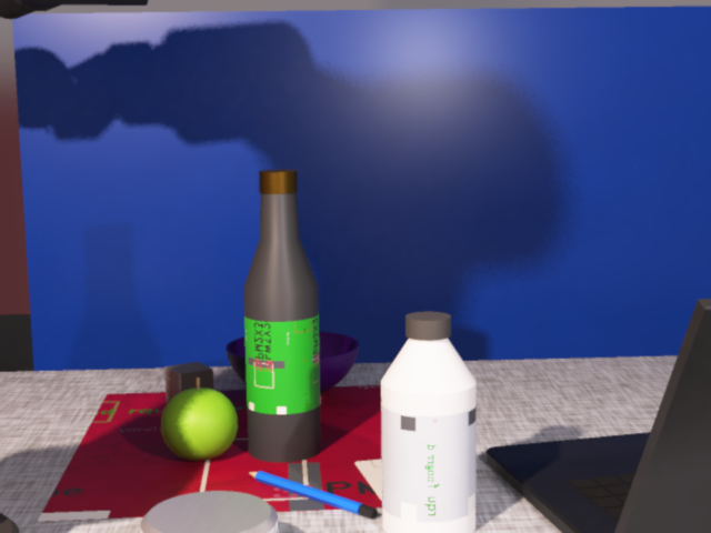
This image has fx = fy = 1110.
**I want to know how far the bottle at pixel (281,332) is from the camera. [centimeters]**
about 87.5 cm

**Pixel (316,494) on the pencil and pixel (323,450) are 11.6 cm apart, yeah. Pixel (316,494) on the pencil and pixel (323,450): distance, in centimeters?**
11.6 cm

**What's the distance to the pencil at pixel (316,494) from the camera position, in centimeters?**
about 80.4 cm

